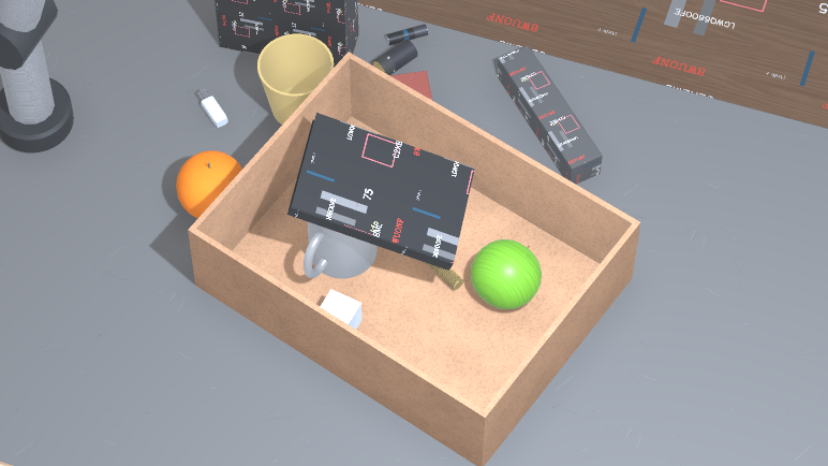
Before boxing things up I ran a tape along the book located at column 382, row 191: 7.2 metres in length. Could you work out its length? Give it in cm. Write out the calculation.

7.2 metres can't be right, so I'll go by the picture.
Distance: about 273.3 cm
Opposite edges: (302, 163), (462, 219)
Span in pixels = sqrt((462 - 302)^2 + (219 - 163)^2) = 170 px
Focal length: about 2460 px
Real span = distance * span in pixels / focal length = 273.3 * 170 / 2460 = 18.9 cm
